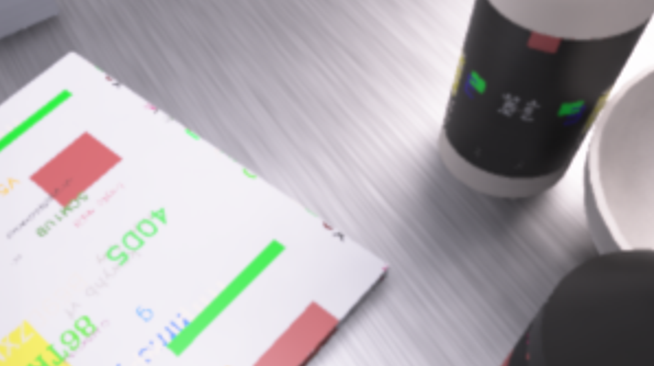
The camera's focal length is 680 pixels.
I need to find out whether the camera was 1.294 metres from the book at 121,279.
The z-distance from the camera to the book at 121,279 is 0.289 metres.
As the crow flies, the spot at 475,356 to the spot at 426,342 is 0.019 metres.
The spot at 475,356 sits 0.287 metres from the camera.
